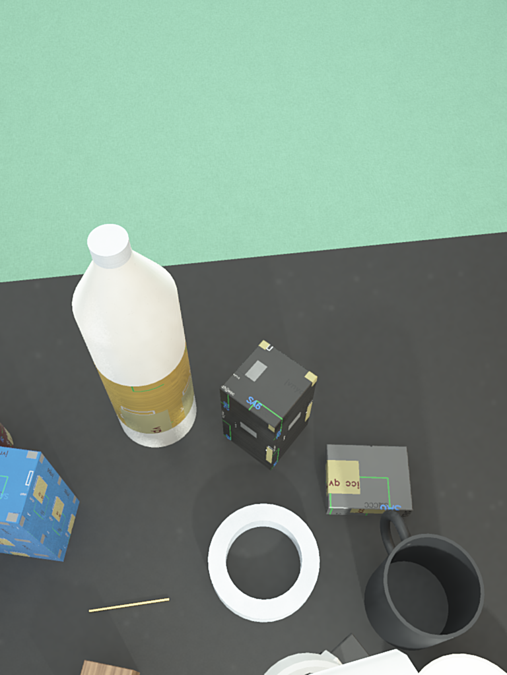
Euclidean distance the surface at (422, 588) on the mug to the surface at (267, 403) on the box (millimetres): 245
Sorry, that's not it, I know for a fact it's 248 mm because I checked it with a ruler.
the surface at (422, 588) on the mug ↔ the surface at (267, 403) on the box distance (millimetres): 248
